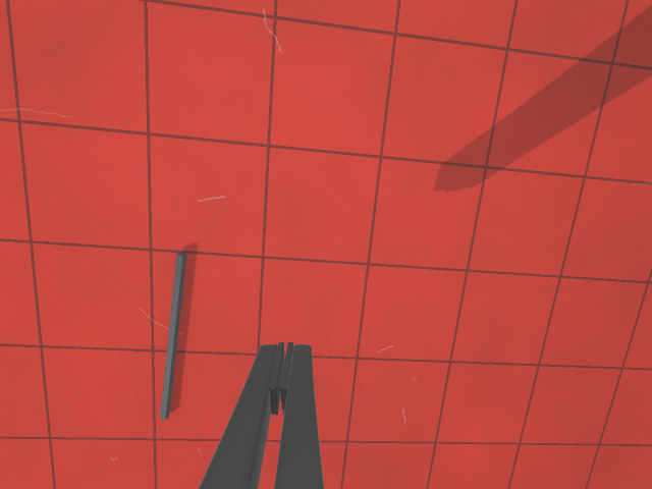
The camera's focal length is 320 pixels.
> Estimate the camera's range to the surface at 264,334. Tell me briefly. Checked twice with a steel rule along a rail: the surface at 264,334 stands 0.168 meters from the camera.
0.168 meters, as you mentioned.
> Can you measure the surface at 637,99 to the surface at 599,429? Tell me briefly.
0.19 meters
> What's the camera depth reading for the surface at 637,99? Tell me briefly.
The camera is 0.158 meters from the surface at 637,99.
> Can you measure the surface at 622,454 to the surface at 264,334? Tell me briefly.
Straight line: 0.24 meters.
